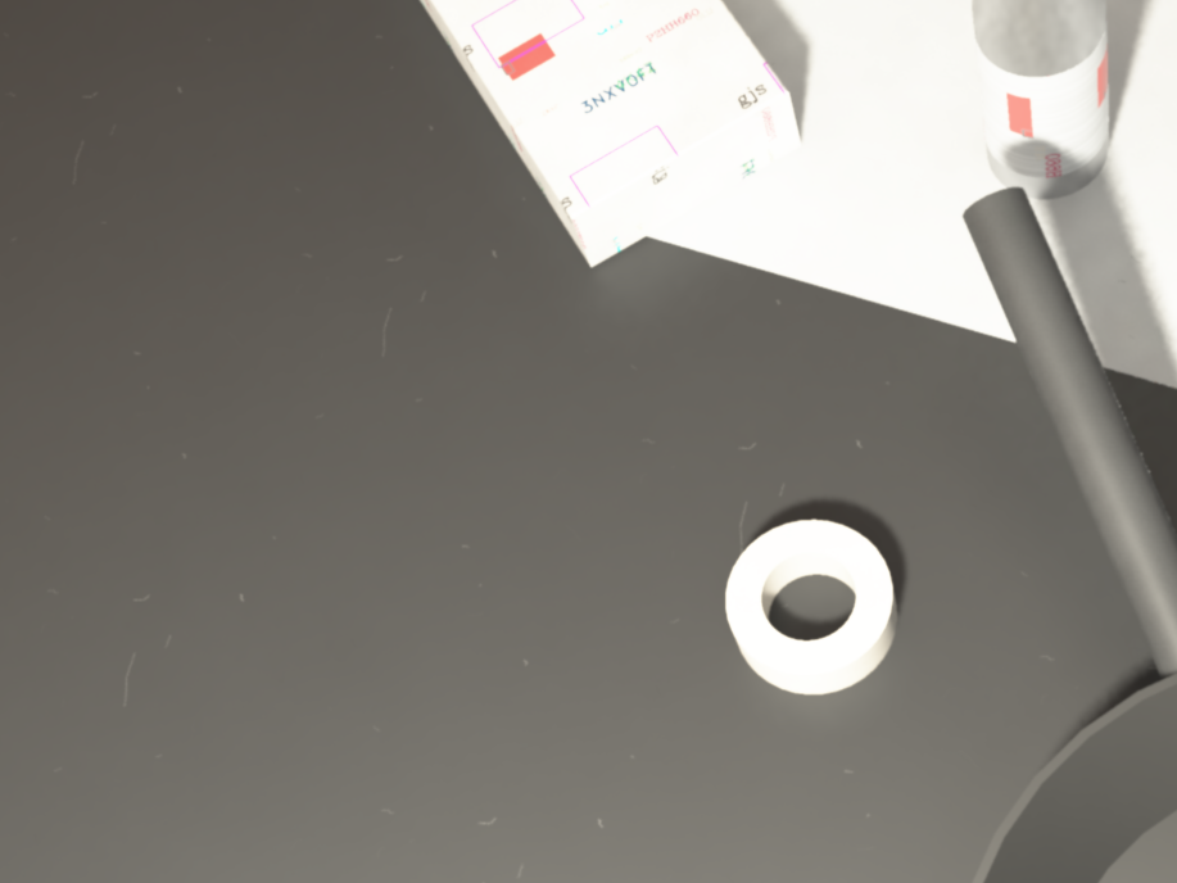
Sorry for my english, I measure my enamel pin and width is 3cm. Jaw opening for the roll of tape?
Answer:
5cm
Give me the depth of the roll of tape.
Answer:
83cm
